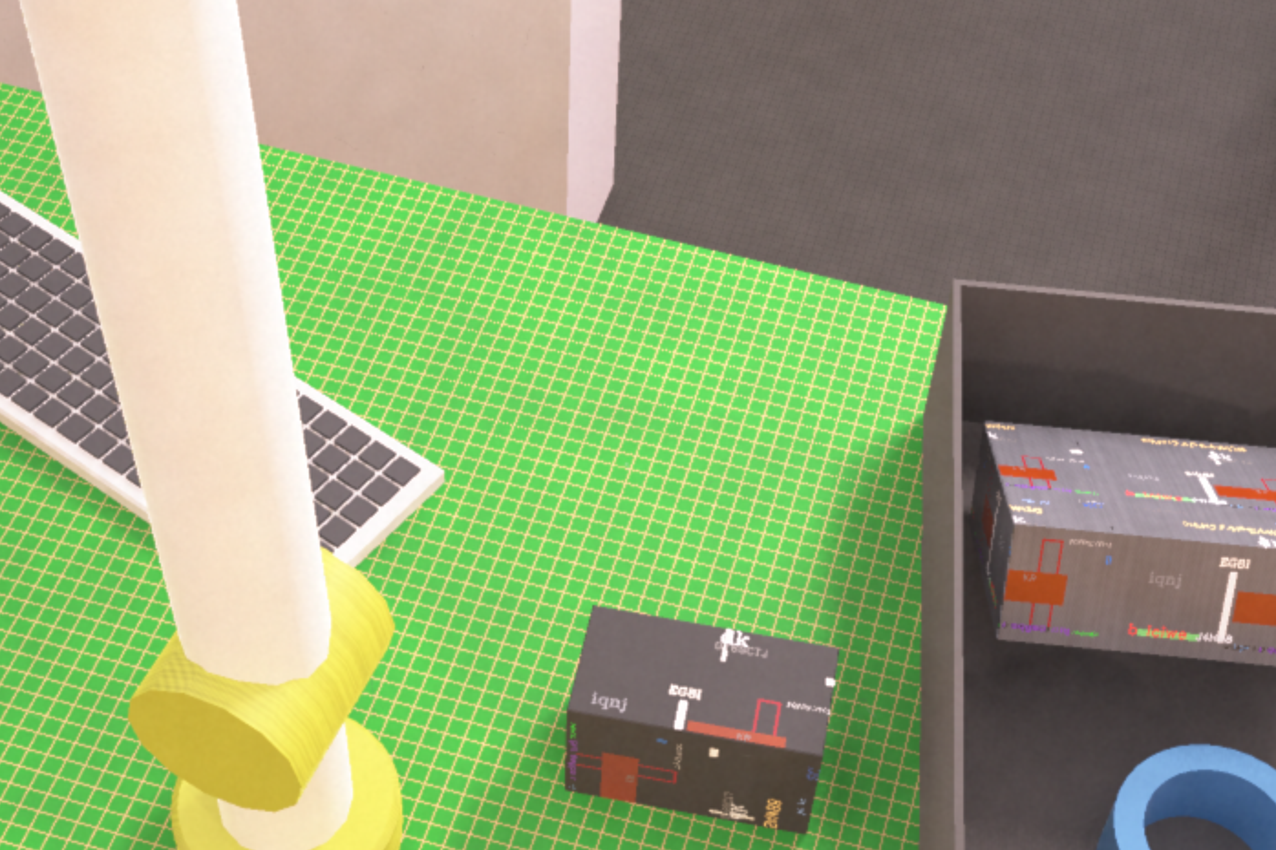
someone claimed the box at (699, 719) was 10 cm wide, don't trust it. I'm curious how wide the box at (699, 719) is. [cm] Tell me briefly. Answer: Somewhere near 12.9 cm.
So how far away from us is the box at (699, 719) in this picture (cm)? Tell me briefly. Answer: Close to 109.4 cm.
